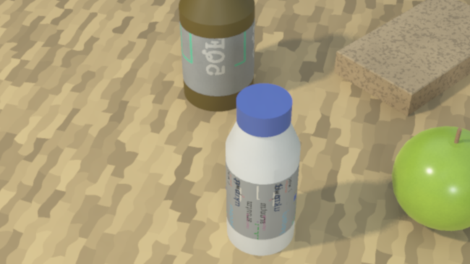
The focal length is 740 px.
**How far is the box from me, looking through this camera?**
561mm

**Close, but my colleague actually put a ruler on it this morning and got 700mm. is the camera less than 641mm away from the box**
no

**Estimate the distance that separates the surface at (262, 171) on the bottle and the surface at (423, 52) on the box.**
283mm

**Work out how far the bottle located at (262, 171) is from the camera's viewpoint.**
502mm

